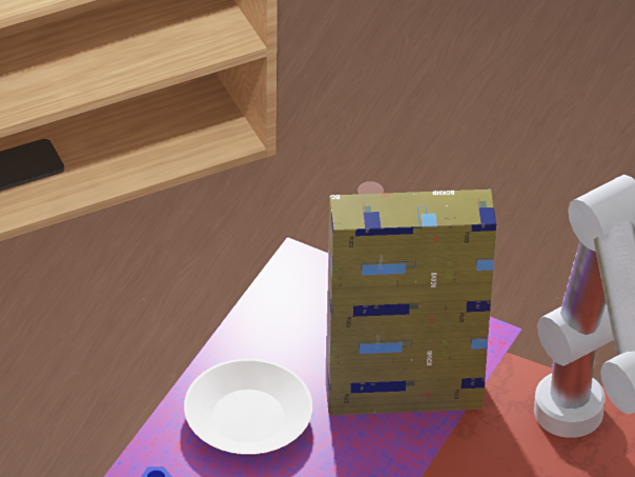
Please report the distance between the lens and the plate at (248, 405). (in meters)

Roughly 3.99 meters from the viewpoint.

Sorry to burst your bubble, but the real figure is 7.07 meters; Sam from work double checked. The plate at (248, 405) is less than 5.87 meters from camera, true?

no

